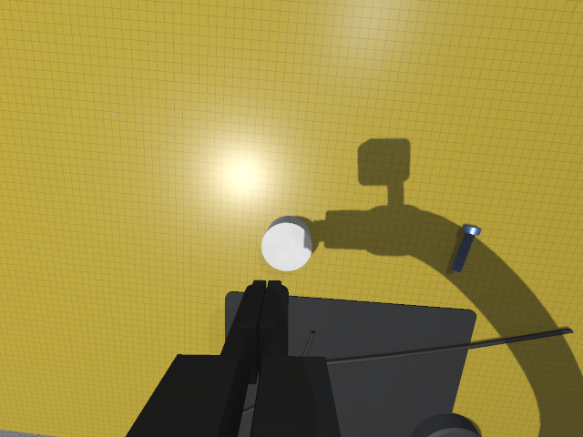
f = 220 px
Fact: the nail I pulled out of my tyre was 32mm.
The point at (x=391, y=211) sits 252mm from the camera.
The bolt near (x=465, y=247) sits 247mm from the camera.
